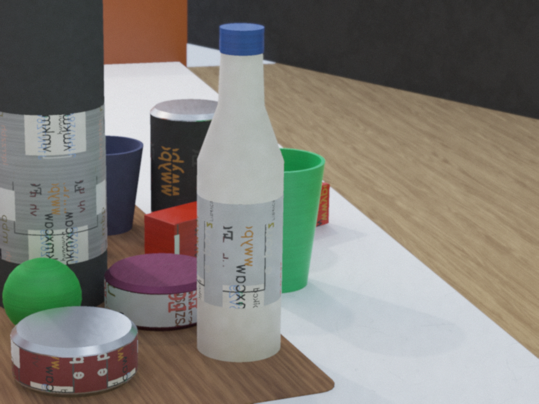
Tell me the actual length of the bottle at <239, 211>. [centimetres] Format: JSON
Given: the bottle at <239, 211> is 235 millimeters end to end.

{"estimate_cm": 23.5}

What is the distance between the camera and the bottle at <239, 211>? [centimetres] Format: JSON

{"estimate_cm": 97.3}

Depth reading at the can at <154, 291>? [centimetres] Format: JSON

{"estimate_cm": 104.6}

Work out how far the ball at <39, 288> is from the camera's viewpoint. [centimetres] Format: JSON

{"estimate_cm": 101.5}

